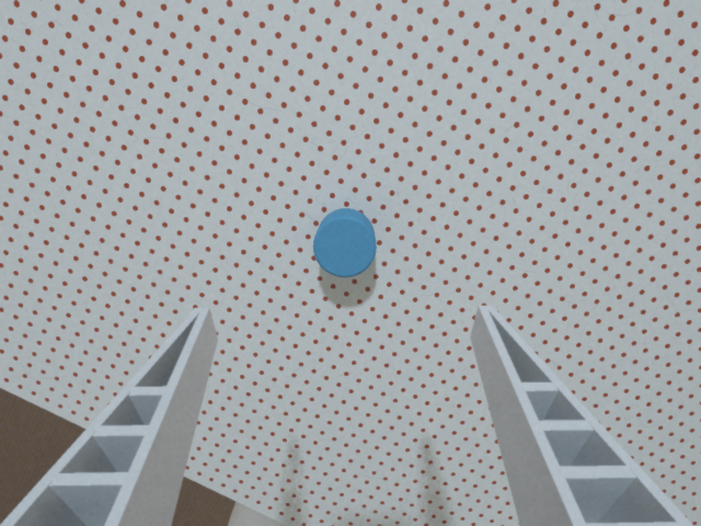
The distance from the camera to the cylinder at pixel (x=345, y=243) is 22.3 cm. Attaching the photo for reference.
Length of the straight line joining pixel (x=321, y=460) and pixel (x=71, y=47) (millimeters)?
The segment joining pixel (x=321, y=460) and pixel (x=71, y=47) has a length of 290 mm.
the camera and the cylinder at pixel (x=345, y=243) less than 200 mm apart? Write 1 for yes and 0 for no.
0
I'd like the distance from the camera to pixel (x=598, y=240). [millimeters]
Measured from the camera, pixel (x=598, y=240) is 249 mm away.
